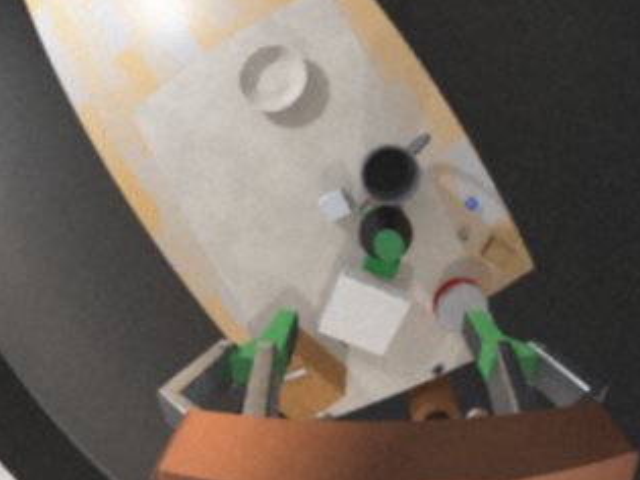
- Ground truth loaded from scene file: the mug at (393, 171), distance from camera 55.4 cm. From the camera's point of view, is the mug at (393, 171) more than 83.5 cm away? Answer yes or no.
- No
